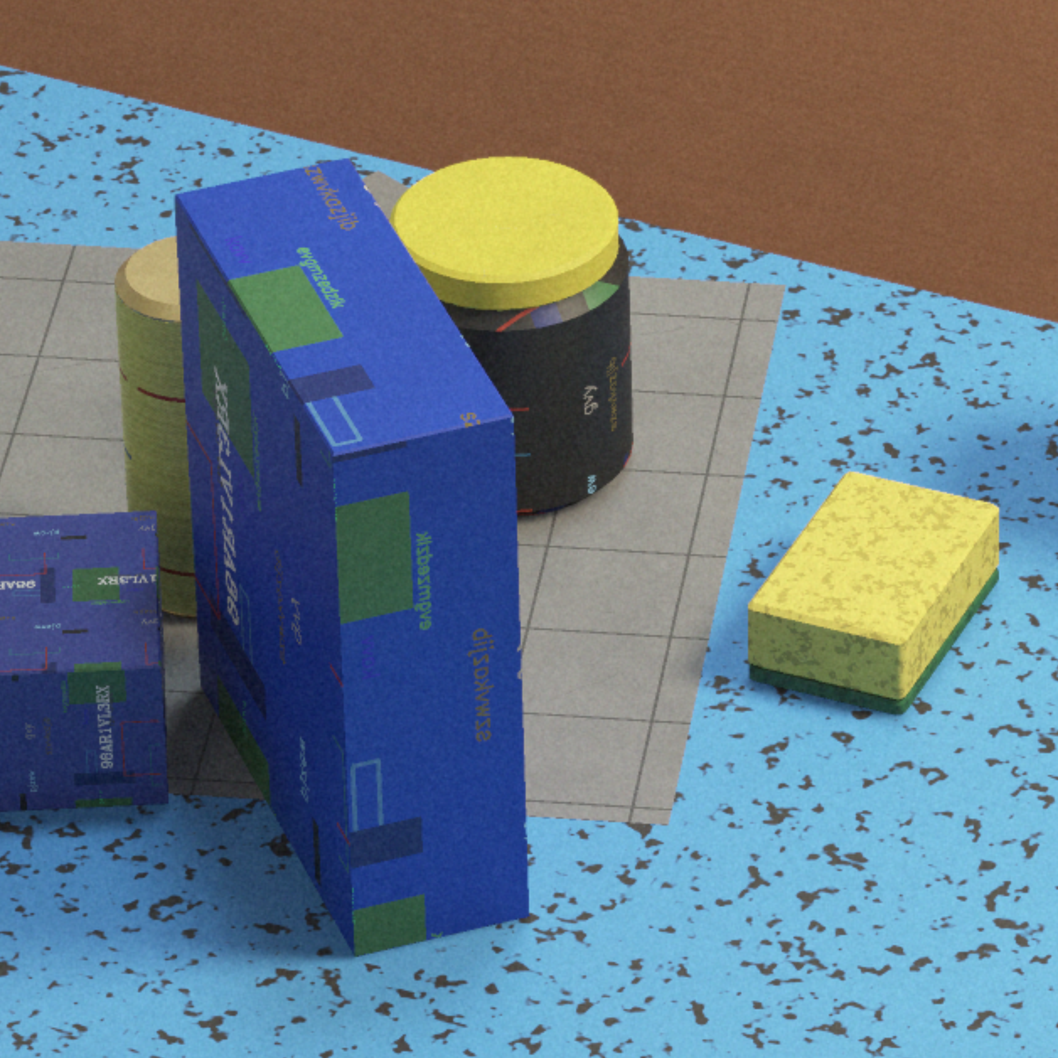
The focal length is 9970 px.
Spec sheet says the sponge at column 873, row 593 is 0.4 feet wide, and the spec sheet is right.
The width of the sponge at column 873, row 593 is 0.4 feet.
